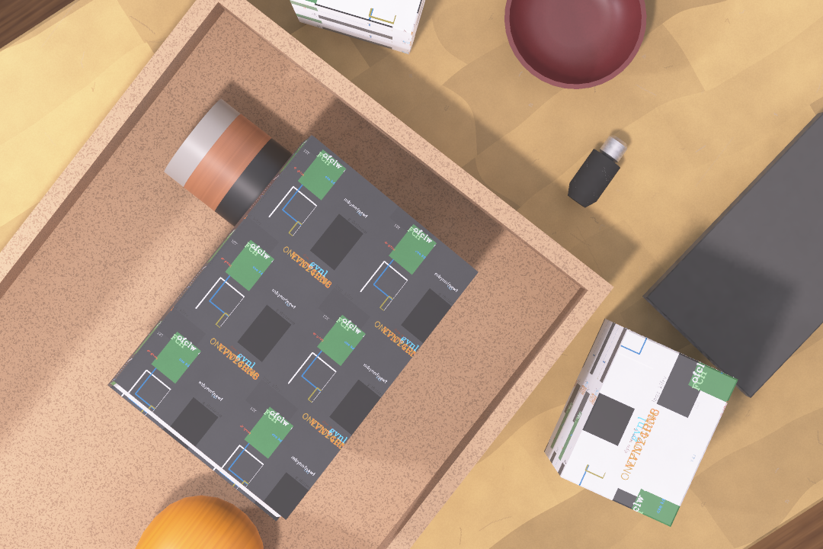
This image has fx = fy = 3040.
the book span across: 0.13 m
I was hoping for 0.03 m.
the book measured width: 0.13 m
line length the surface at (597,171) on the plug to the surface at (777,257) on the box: 0.12 m
